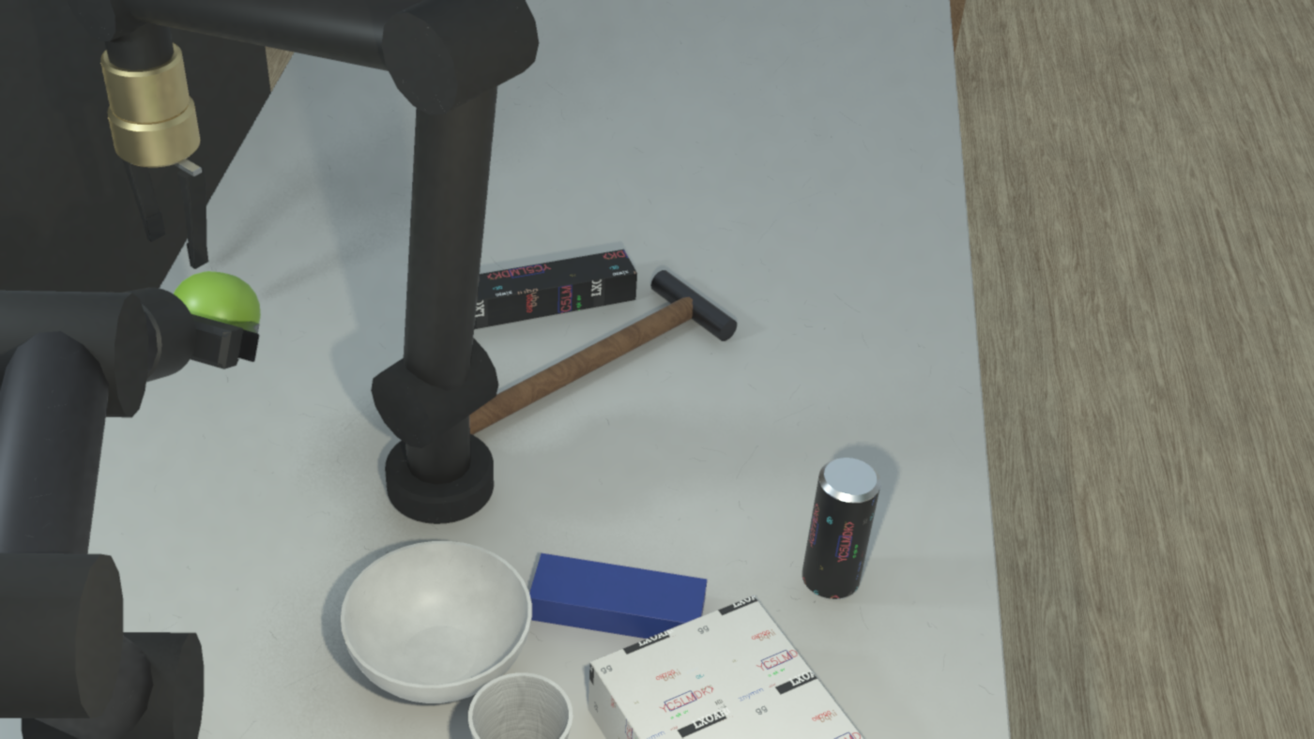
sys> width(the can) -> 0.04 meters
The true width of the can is 0.04 meters.
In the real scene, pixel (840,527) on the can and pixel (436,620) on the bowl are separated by 0.28 meters, point to point.
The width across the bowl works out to 0.12 meters.
